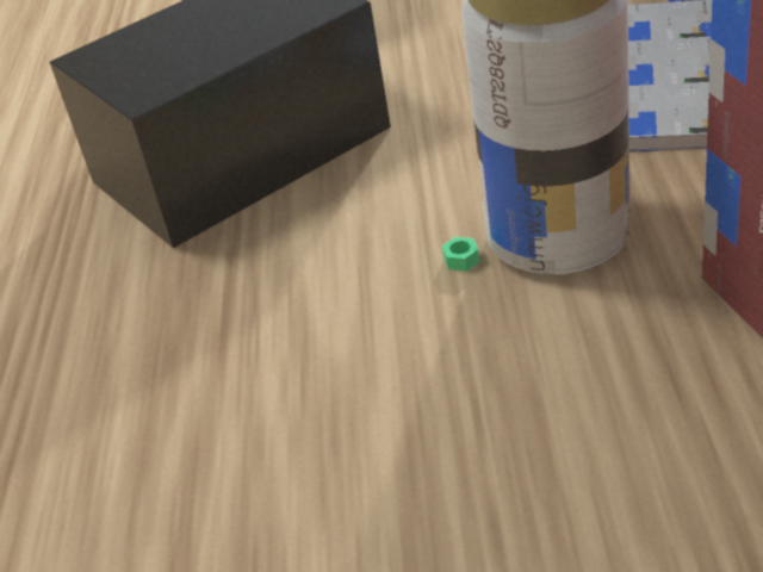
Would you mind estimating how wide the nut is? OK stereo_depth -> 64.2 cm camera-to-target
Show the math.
Distance ≈ 64.2 cm (given)
Endpoints: (444, 254), (478, 254)
Apparent span = 478 − 444 = 34 px
Focal length ≈ 1190 px
Physical span = distance × apparent span / focal length = 64.2 × 34 / 1190 = 1.8 cm
